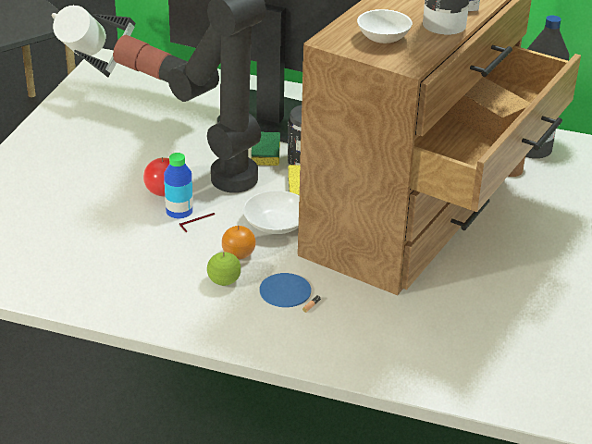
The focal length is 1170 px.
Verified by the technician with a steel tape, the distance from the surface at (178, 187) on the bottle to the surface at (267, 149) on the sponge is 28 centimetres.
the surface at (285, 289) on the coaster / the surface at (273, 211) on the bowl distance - 25 centimetres
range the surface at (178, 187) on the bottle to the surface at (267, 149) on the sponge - 28 centimetres
